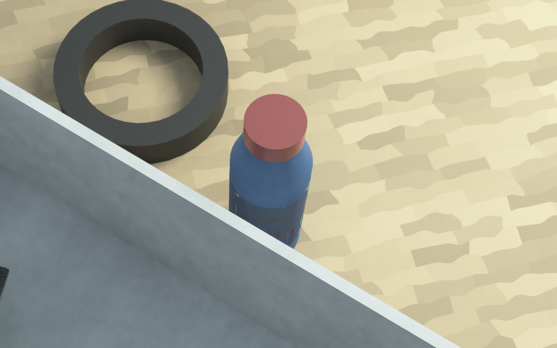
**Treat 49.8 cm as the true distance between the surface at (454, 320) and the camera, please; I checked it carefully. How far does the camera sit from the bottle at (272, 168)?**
approx. 41.5 cm

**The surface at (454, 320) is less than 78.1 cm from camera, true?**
yep

